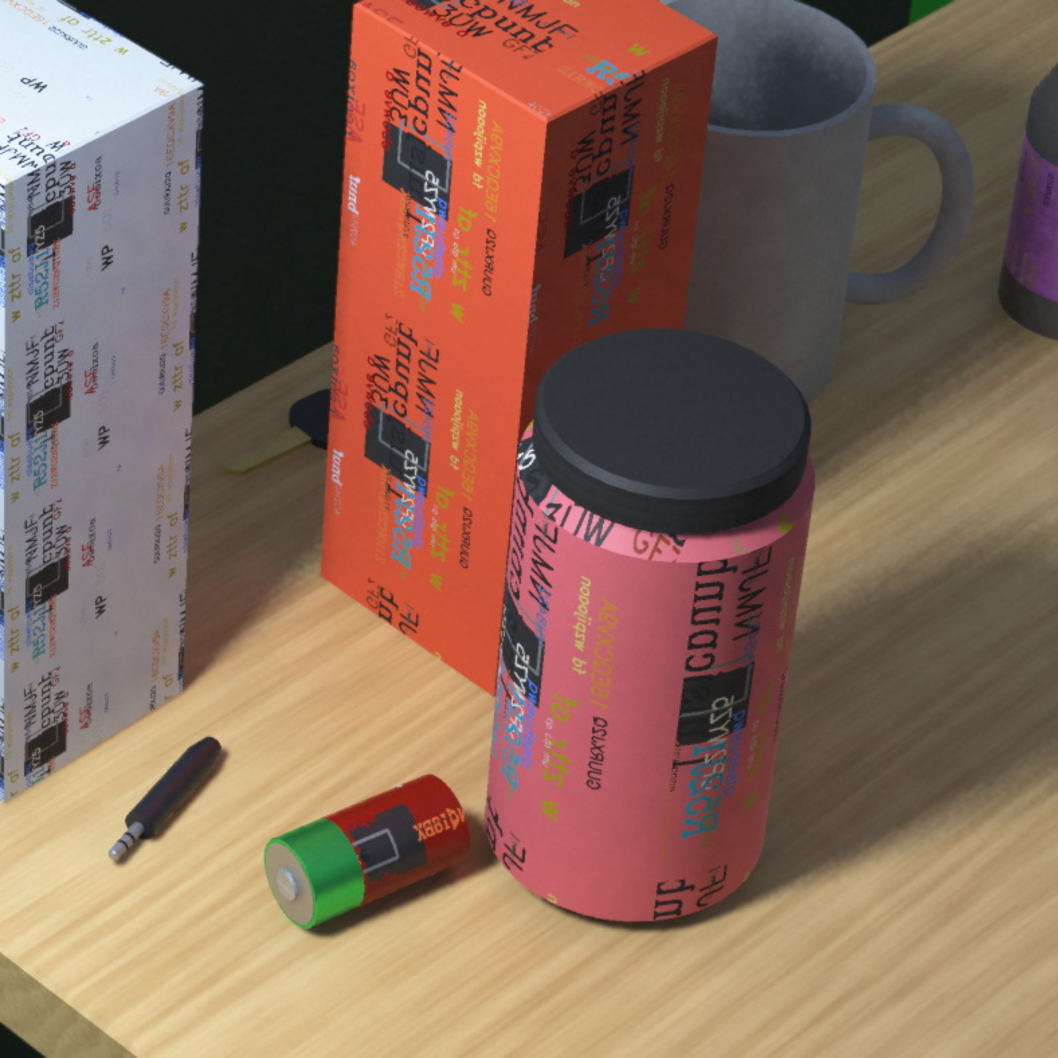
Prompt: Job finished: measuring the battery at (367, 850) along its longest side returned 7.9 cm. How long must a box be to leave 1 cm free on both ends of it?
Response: 9.9 cm

